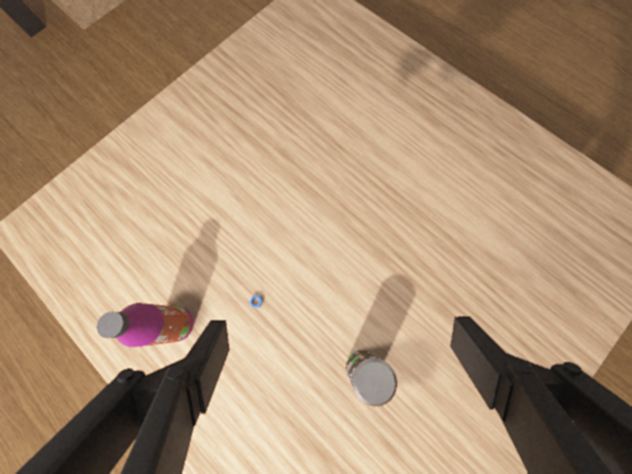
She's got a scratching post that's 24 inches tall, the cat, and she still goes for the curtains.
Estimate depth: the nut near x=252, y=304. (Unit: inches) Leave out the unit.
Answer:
20
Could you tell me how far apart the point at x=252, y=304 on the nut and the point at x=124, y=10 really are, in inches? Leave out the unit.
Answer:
78
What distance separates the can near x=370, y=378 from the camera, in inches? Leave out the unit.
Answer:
15
